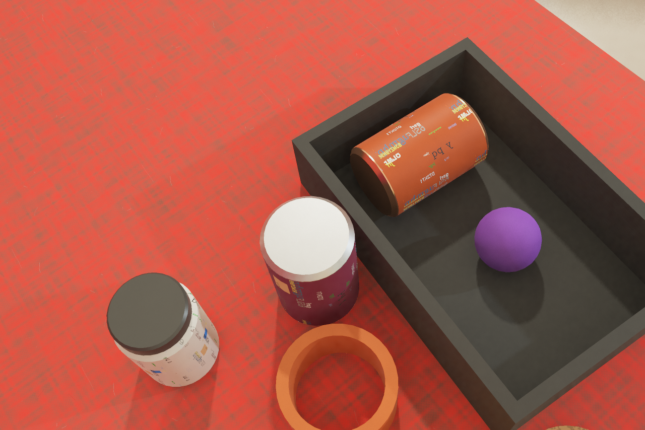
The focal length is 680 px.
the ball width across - 5.5 centimeters
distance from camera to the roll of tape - 56.6 centimeters
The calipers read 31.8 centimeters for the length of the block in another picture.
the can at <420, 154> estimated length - 12.5 centimeters
